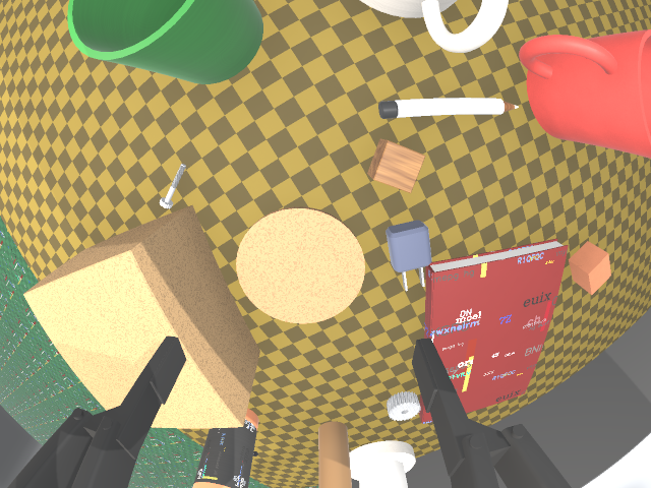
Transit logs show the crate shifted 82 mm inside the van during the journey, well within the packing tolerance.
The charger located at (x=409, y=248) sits 185 mm from the camera.
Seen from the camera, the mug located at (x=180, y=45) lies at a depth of 85 mm.
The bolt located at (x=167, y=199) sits 181 mm from the camera.
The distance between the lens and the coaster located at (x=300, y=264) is 203 mm.
